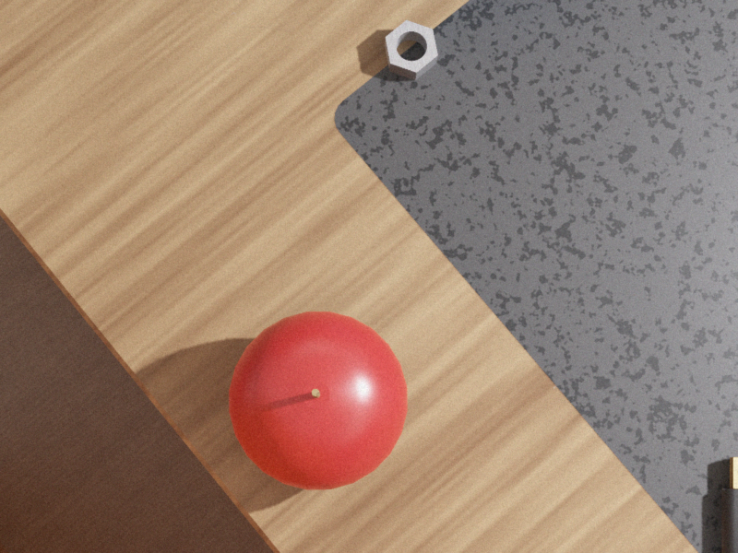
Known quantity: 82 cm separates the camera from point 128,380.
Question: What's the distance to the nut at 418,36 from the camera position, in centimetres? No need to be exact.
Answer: 36

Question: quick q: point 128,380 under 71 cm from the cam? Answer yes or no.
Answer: No.

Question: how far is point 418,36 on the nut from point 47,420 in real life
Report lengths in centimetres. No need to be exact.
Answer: 53

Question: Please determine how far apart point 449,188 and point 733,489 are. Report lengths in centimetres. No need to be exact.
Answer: 11

